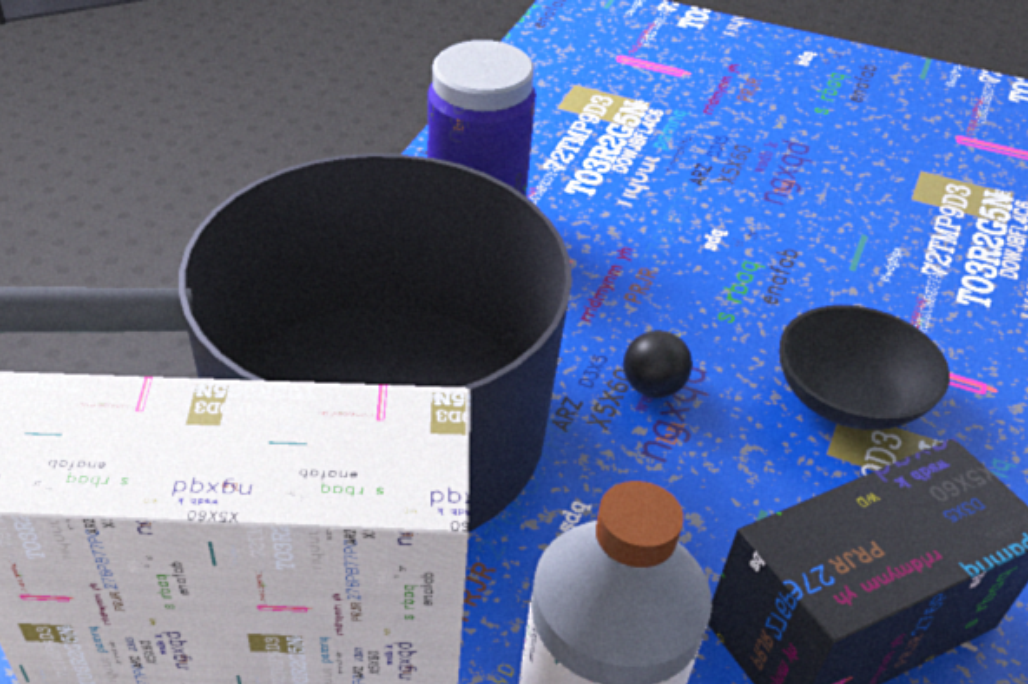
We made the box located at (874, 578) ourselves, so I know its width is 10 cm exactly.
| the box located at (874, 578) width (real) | 10 cm |
